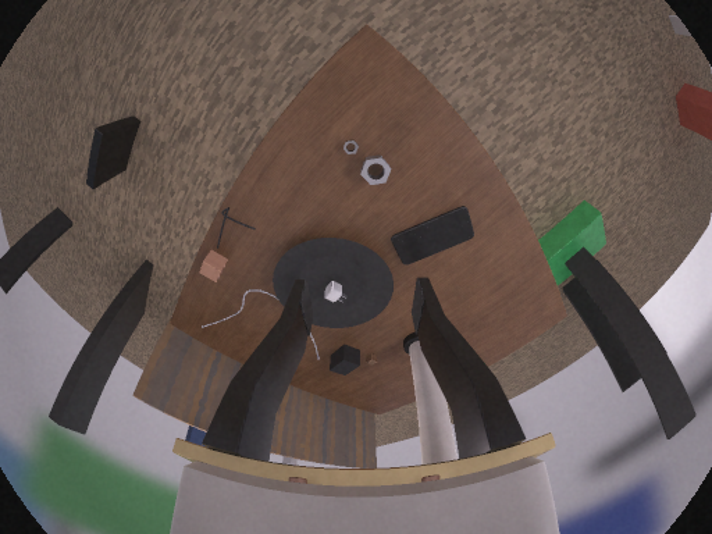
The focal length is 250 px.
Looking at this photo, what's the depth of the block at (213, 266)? Roughly 42.4 cm.
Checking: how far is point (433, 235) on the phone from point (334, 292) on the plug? Roughly 20.5 cm.
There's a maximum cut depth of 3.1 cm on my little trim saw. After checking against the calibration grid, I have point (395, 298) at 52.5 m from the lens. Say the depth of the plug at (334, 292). Roughly 46.6 cm.
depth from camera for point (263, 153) Roughly 34 cm.
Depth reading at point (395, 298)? That 52.5 m doesn't fit this picture. I'd estimate 52.5 cm.
